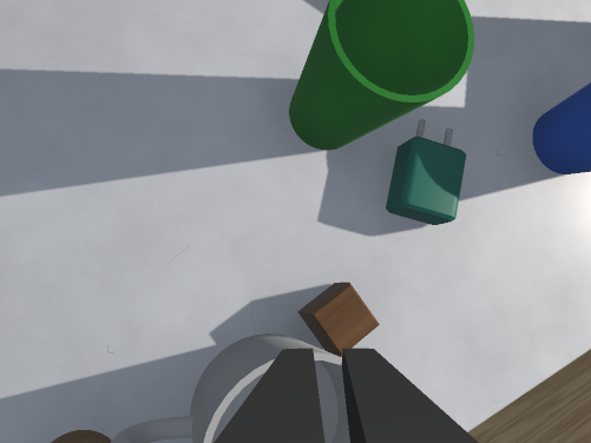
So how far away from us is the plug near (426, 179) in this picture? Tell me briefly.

That's 0.29 m.

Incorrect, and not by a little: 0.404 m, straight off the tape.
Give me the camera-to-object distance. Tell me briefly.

0.404 m.

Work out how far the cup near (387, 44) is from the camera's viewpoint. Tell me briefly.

0.361 m from the camera.

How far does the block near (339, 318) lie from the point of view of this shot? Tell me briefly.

That's 0.368 m.

